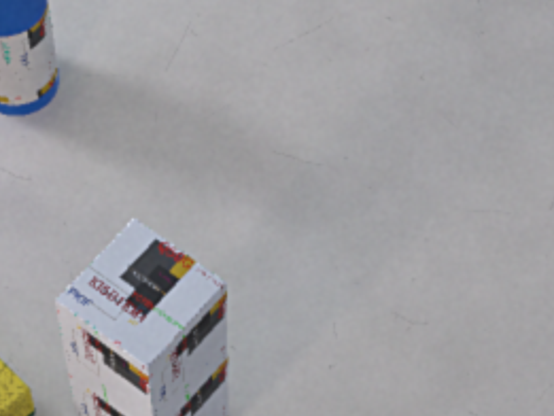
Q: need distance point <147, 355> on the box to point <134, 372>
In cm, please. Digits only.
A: 2.2
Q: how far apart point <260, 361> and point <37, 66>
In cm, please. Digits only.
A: 27.3
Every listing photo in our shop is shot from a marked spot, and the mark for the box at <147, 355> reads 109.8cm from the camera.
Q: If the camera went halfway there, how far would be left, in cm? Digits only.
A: 54.9
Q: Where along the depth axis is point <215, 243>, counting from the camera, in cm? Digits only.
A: 137.1
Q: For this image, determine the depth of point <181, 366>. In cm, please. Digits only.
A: 114.3
